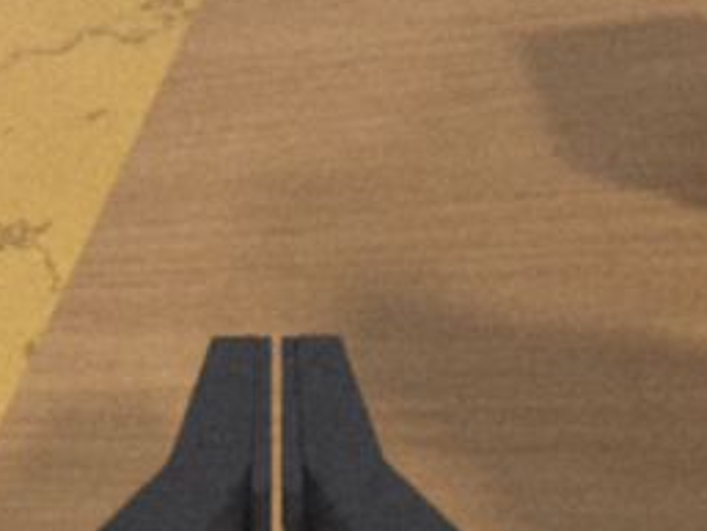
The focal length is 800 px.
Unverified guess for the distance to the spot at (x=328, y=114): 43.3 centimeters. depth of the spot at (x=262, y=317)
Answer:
around 18.3 centimeters
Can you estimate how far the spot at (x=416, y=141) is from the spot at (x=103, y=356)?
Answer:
around 10.1 centimeters
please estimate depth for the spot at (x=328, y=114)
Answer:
around 23.8 centimeters
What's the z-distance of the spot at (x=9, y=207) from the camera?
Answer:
around 22.9 centimeters
